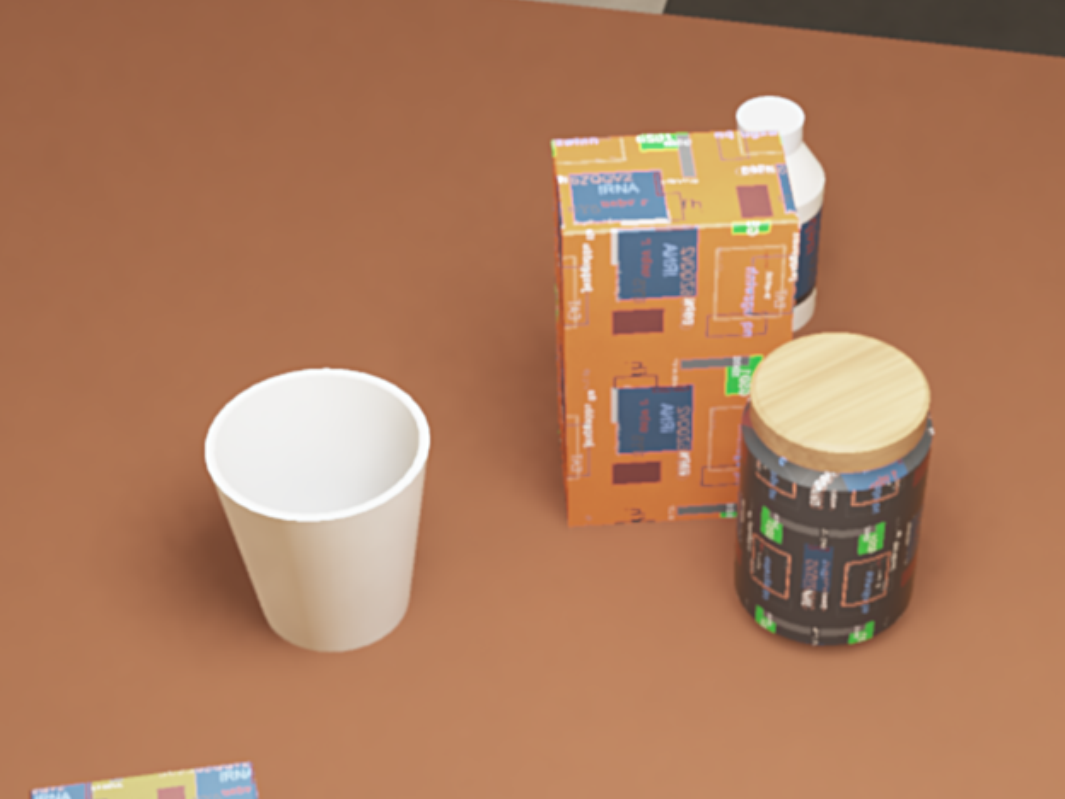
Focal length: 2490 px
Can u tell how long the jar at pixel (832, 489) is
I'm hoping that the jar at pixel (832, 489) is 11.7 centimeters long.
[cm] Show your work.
Depth ≈ 103.7 cm
Endpoints: (810, 642), (848, 335)
Size in pixels = √((848 - 810)² + (642 - 335)²) = 309 px
Physical size = depth · size in pixels / focal length = 103.7 · 309 / 2490 = 12.9 cm
